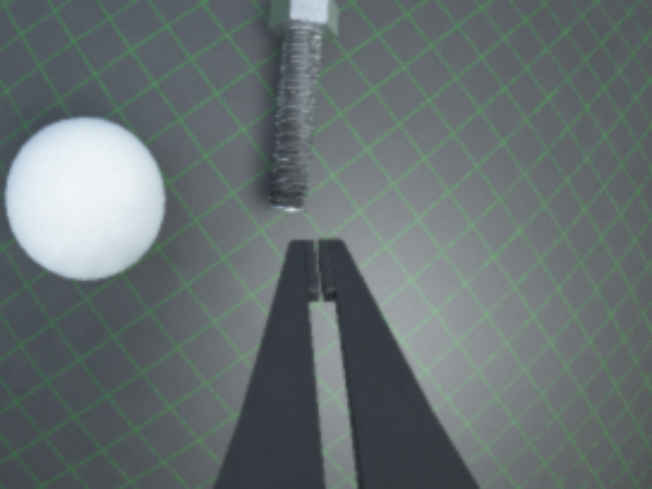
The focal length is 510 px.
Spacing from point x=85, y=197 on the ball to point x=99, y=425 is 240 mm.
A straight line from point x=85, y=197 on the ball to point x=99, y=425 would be 240 mm long.
